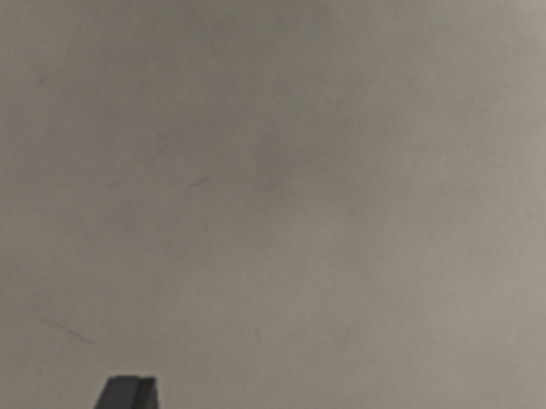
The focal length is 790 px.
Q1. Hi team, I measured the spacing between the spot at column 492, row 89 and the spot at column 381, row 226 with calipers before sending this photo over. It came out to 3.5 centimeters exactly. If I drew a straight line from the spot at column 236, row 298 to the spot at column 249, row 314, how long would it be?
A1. I get 0.5 centimeters.

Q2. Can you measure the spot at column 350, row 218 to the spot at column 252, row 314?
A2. 3 centimeters

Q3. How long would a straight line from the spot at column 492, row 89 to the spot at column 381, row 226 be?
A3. According to the information above, 3.5 centimeters.

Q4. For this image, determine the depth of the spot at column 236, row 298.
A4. Depth: 16.8 centimeters.

